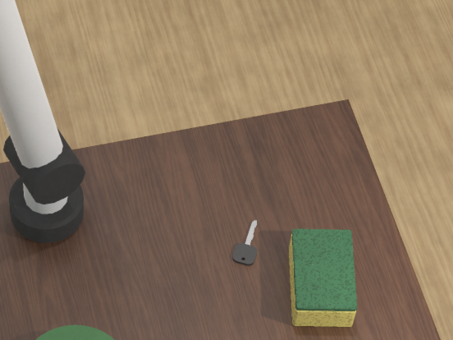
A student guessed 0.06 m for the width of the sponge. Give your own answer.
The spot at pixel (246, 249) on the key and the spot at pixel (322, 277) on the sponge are 0.1 m apart.
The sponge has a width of 0.07 m.
